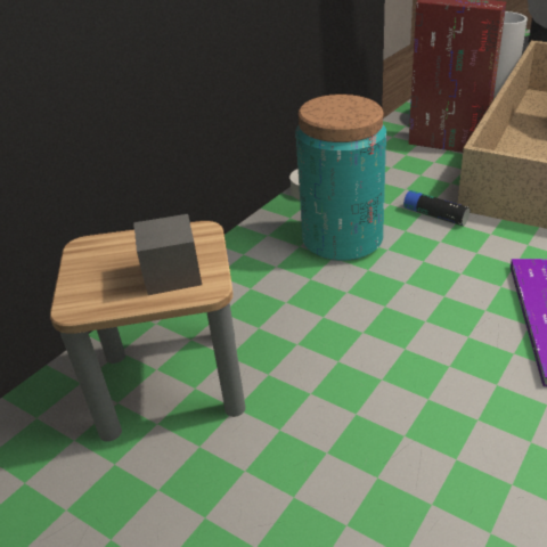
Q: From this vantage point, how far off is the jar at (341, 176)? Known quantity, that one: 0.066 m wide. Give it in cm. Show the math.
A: Actual span = 6.6 cm (your figure)
Edge pixels: (299, 177), (384, 177)
Apparent span = 384 - 299 = 85 px
Focal length: about 630 px
Depth = focal length * actual span / apparent span = 630 * 6.6 / 85 = 48.9 cm
